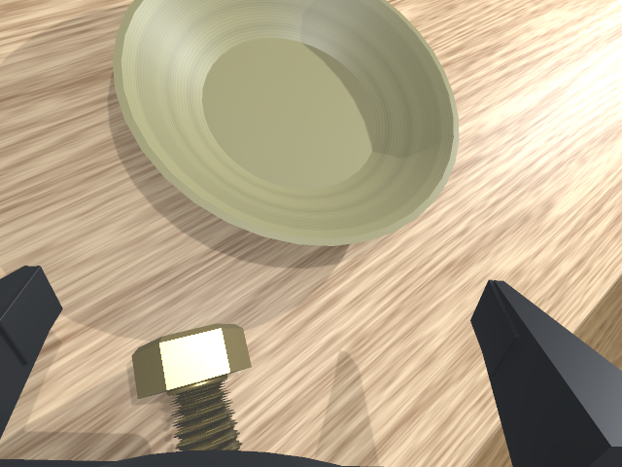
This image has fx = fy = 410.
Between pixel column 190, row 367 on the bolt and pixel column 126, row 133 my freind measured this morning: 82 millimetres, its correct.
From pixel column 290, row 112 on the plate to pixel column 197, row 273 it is 69 millimetres.
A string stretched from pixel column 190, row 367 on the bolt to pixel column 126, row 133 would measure 82 millimetres.
